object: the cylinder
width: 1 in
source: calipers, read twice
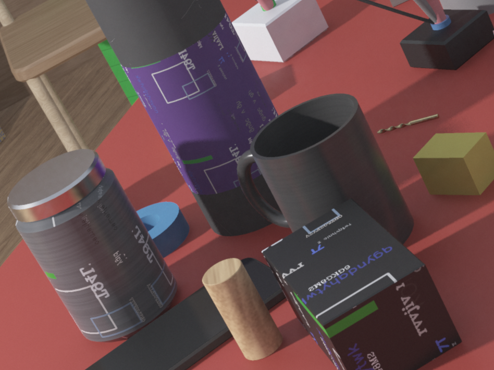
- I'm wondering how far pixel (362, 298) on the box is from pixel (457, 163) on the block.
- 7.1 in
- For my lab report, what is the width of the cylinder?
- 1 in
